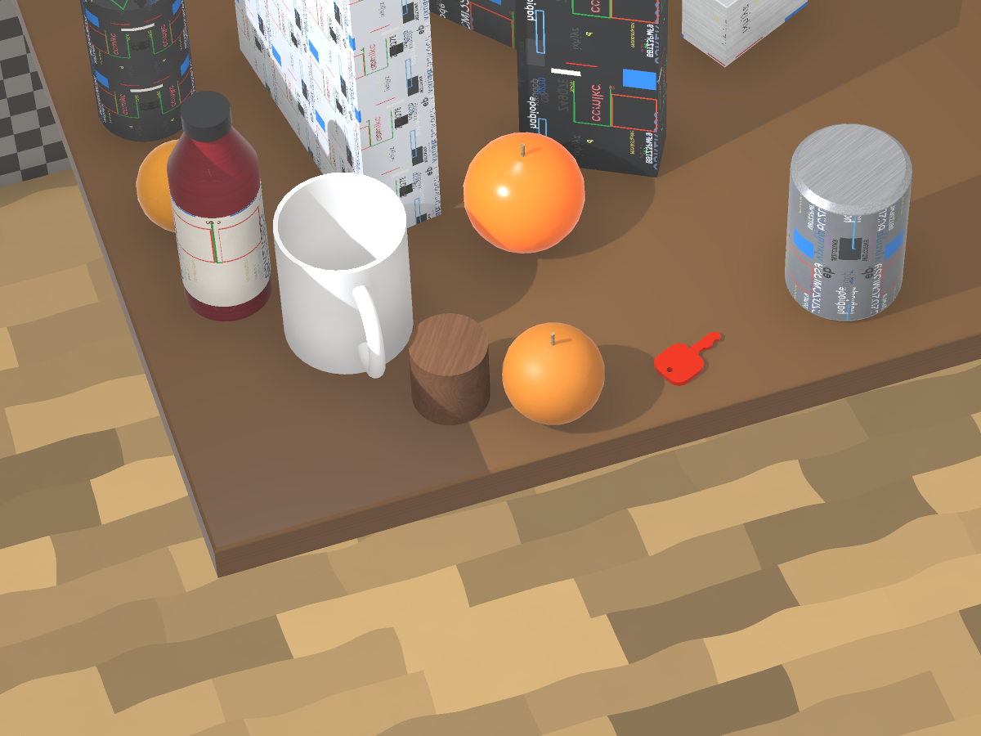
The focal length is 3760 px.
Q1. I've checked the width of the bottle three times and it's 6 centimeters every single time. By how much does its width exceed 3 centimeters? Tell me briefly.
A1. That comes to 3 centimeters.

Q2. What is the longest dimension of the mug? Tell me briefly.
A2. The span of the mug along its longest direction is 14 centimeters.

